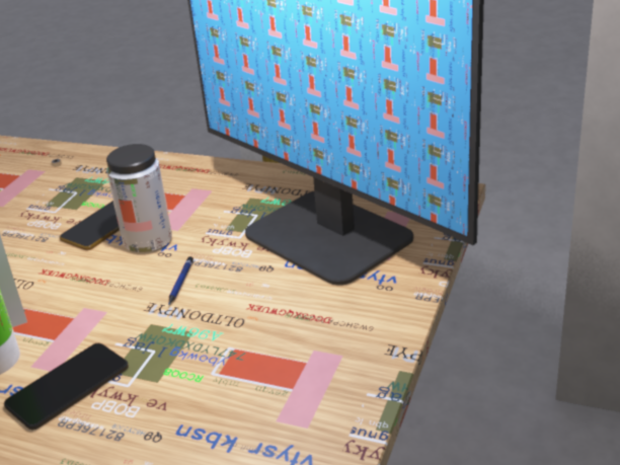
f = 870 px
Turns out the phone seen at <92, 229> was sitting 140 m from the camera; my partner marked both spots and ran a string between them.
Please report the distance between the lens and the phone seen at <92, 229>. That 140 m doesn't fit this picture. I'd estimate 137 centimetres.
